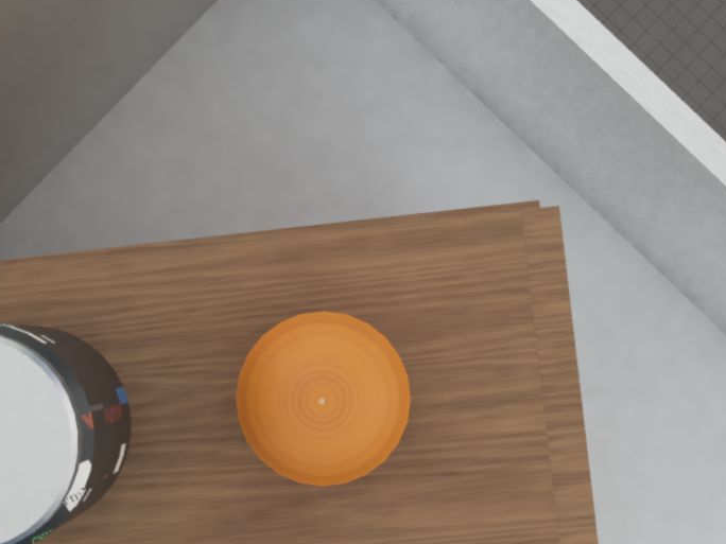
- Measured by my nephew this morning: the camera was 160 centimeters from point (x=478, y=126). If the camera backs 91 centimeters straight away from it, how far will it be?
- 251 centimeters
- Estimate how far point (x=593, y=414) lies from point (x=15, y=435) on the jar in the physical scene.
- 97.8 centimeters
